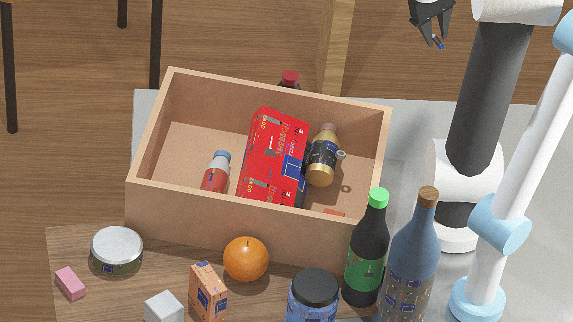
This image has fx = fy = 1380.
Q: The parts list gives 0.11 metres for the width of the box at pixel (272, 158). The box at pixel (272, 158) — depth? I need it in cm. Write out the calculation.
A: True size ~ 11.0 cm (as stated)
Opposite edges: (245, 150), (302, 161)
Size in pixels = sqrt((302 - 245)**2 + (161 - 150)**2) = 58 px
Distance = focal length * true size / size in pixels = 1380 * 11.0 / 58 = 261.7 cm
